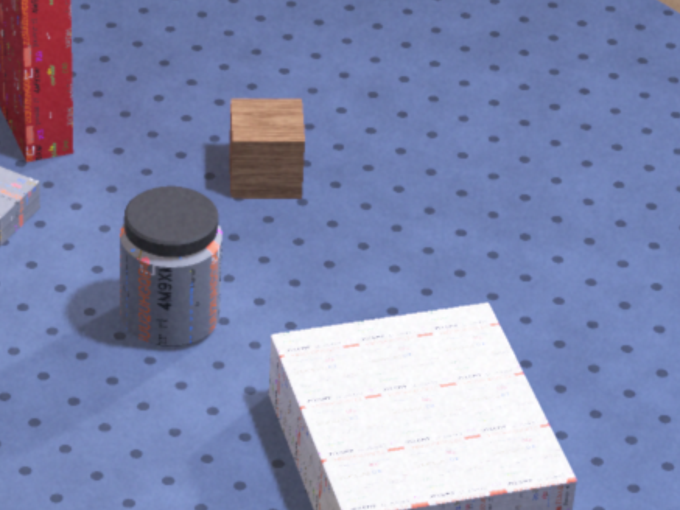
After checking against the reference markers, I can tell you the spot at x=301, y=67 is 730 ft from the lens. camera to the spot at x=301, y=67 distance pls That 730 ft doesn't fit this picture. I'd estimate 7.6 ft.
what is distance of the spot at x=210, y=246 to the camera 6.5 ft
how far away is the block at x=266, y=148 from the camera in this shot 7 ft
